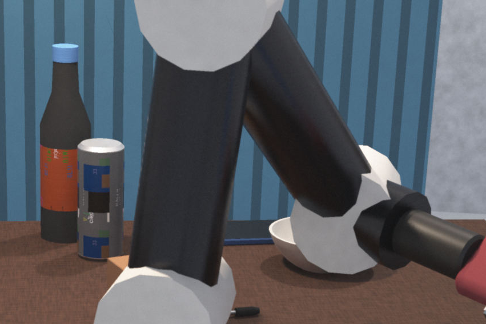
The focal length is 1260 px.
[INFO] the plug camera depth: 1.31 m.
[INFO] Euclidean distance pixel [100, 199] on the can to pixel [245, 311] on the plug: 0.24 m.
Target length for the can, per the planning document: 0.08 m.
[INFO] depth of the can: 1.43 m.
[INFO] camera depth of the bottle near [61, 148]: 1.47 m.
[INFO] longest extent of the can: 0.14 m.
